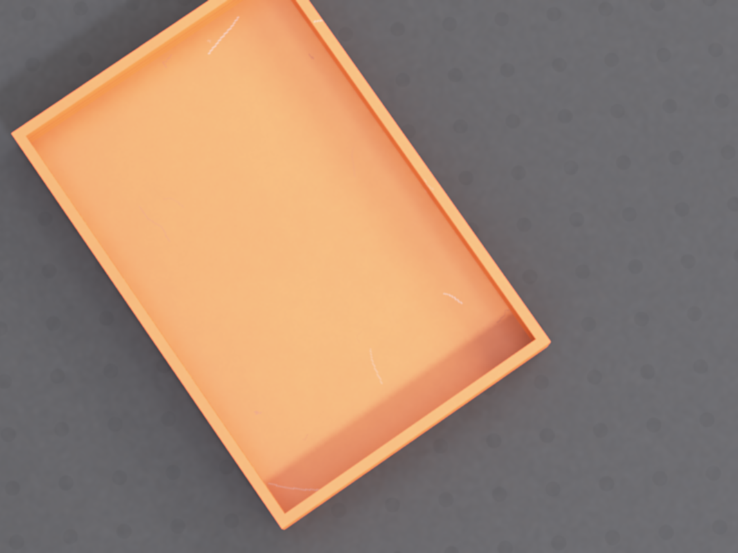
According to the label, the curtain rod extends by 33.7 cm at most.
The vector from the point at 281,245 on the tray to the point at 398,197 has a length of 2.8 cm.
